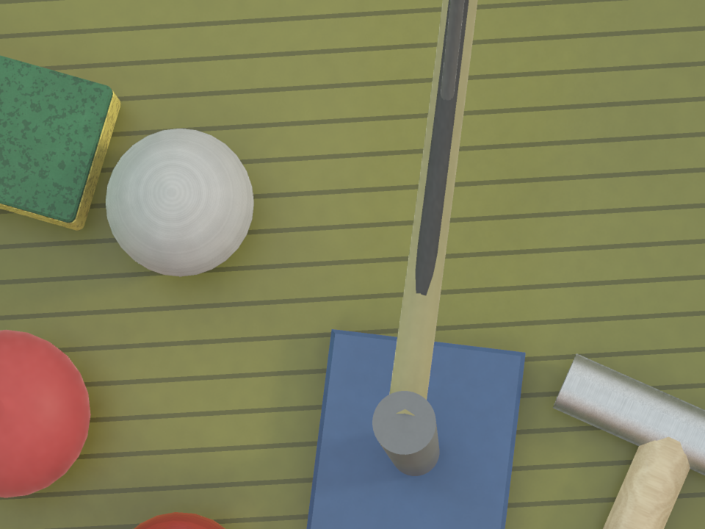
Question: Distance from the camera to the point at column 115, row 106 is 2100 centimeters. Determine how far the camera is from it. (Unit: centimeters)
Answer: About 118.9 centimeters, going by the photo. Is 2100 centimeters a typo?

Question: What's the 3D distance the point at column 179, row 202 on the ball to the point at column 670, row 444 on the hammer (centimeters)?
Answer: The distance is about 24.5 centimeters.

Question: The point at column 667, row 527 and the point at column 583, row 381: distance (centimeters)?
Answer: About 8 centimeters apart.

